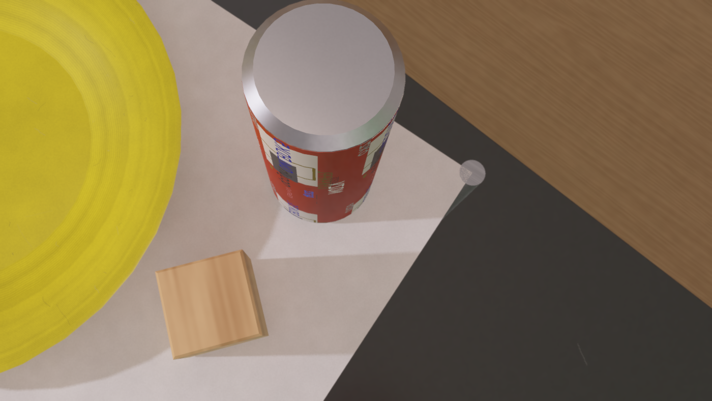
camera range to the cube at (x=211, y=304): 27.3 centimetres
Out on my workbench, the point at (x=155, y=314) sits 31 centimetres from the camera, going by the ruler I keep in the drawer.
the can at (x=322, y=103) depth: 19.7 centimetres
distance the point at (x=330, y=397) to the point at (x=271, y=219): 24.1 centimetres
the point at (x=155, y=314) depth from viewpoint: 31 centimetres
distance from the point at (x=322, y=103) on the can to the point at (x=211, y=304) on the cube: 12.1 centimetres
